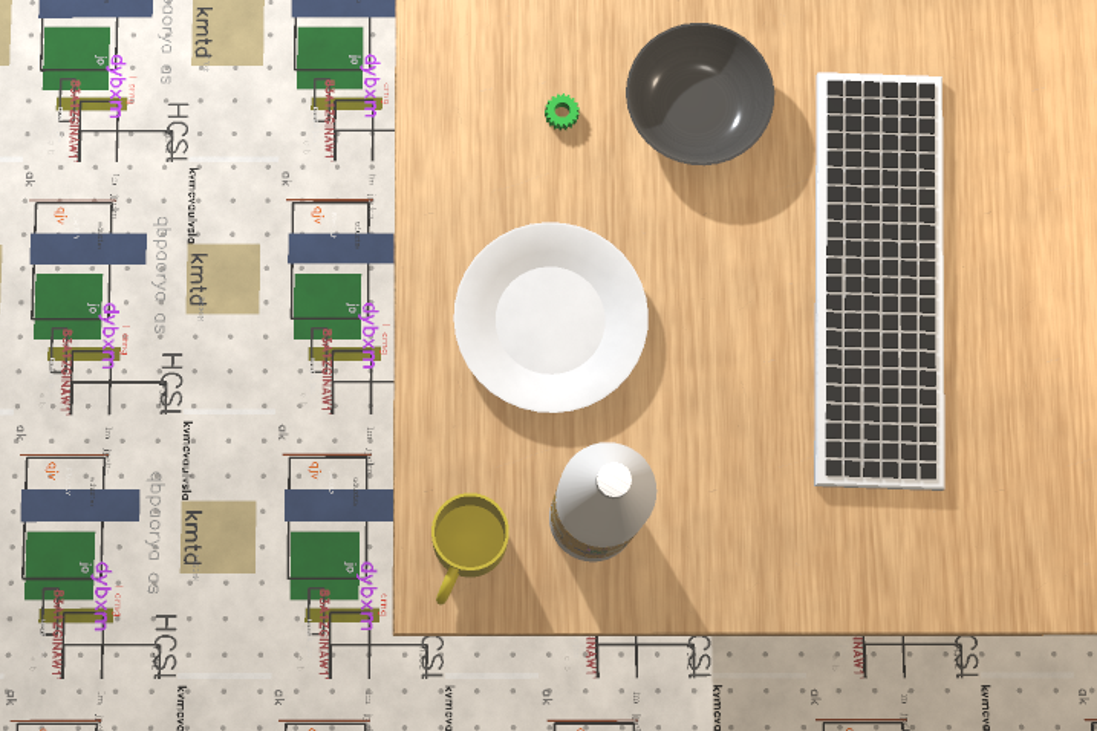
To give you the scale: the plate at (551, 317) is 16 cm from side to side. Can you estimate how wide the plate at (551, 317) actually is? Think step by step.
True size = 16.0 cm (your figure)
No estimate is needed, so the answer is 16.0 cm.
